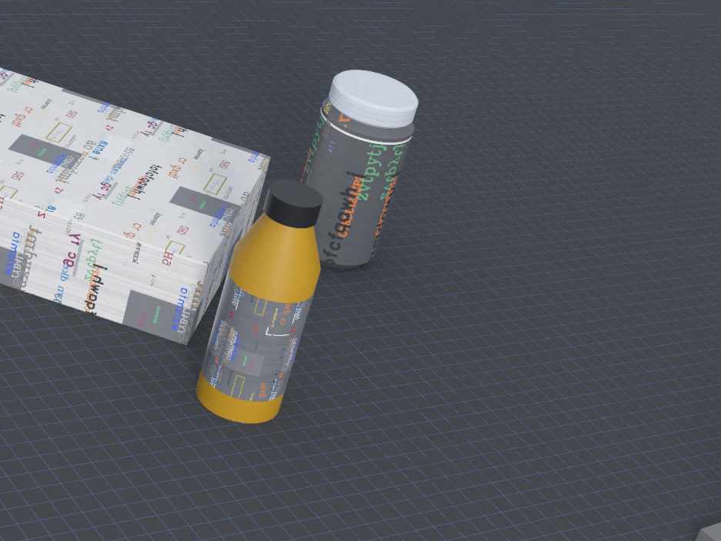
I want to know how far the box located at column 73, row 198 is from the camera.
112.7 centimeters
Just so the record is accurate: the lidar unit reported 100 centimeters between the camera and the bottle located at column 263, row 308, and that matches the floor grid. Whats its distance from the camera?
100 centimeters
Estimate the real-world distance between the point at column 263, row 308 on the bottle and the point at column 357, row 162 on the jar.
20.2 centimeters
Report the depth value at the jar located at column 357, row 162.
117.6 centimeters
